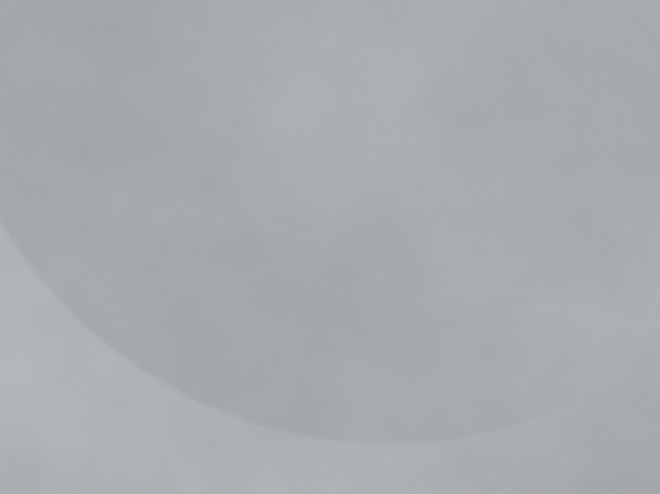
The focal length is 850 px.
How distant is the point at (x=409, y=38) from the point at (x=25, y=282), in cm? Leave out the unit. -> 8.8
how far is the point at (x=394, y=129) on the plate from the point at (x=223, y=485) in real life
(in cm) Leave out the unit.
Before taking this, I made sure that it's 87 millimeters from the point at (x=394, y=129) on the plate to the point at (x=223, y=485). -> 8.7
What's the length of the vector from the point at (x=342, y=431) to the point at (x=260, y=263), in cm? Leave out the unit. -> 4.3
